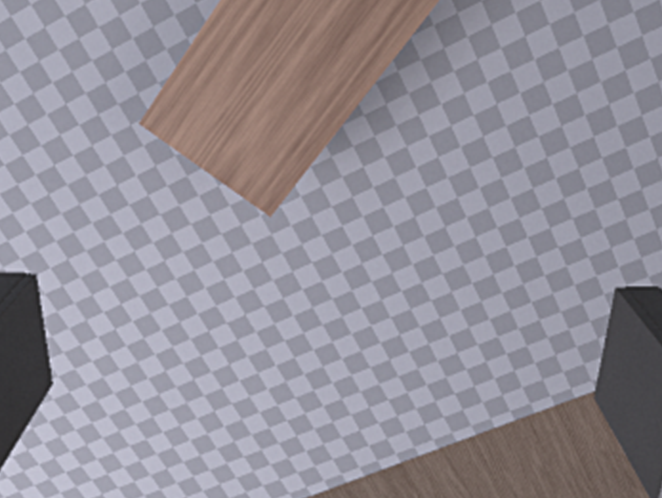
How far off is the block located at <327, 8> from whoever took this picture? 23.7 cm
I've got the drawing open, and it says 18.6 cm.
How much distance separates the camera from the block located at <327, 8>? 18.6 cm
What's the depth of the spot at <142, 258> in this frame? 26.1 cm
